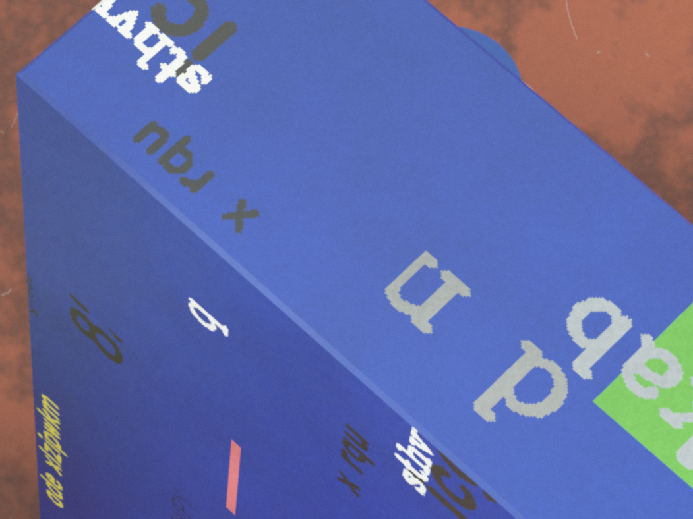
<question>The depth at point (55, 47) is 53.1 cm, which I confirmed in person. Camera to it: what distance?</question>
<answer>I'll go with the given 53.1 cm.</answer>
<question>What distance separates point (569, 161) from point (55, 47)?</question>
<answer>8.2 cm</answer>
